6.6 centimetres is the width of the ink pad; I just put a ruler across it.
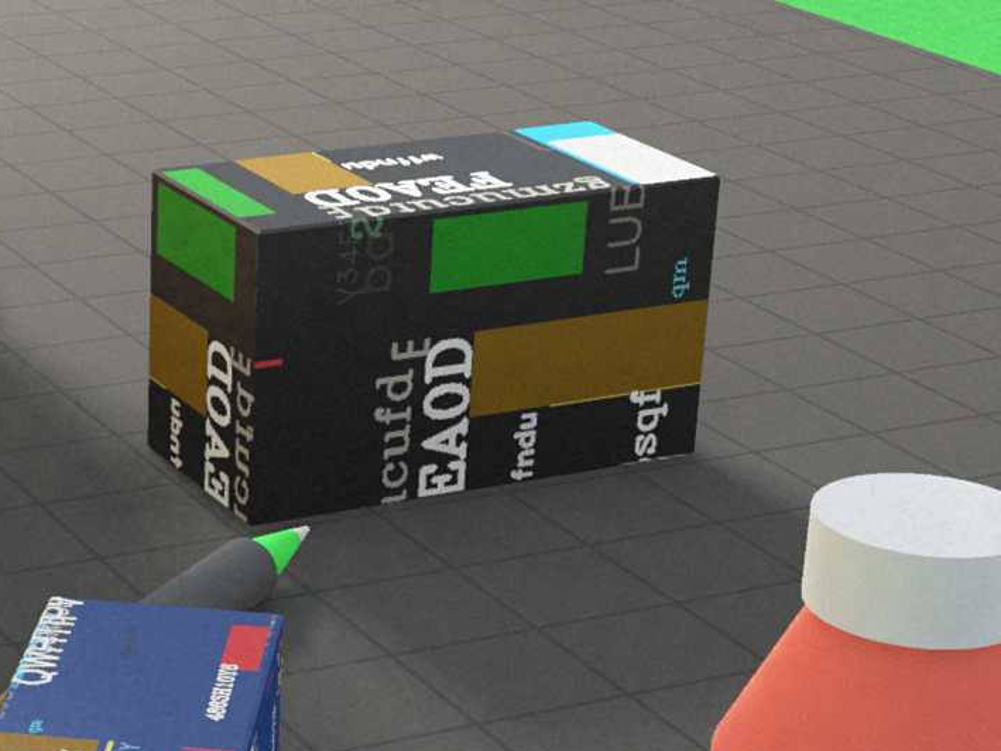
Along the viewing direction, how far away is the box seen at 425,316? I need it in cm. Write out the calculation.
Actual size: about 9.1 cm
Edges: (415, 142), (453, 491)
Apparent size = sqrt((453 - 415)^2 + (491 - 142)^2) = 351 px
Focal length: about 2870 px
Distance from the camera = focal length * actual size / apparent size = 2870 * 9.1 / 351 = 74.4 cm
